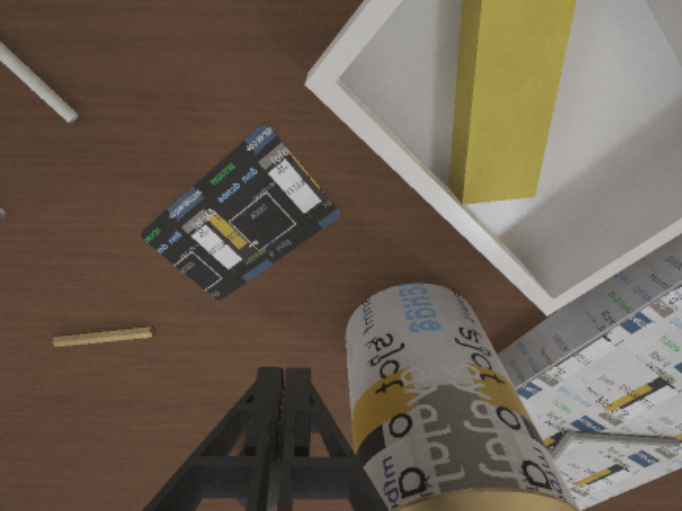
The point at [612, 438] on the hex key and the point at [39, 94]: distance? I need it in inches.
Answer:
13.5
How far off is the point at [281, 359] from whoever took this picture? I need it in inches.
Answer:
8.9
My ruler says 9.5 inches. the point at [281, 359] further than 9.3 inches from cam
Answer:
Yes
